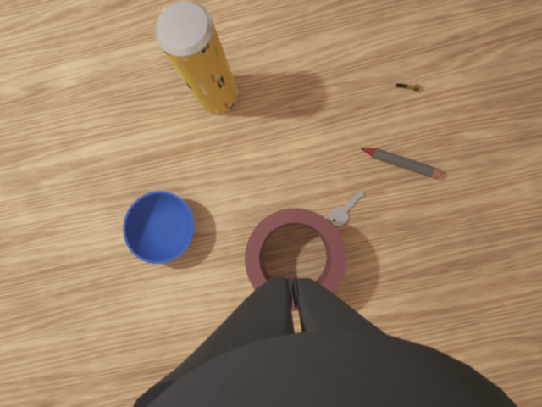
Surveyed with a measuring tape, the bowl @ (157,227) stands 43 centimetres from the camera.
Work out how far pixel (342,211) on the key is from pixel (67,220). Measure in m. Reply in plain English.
I get 0.392 meters.
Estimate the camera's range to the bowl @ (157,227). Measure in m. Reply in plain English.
It's 0.43 meters.
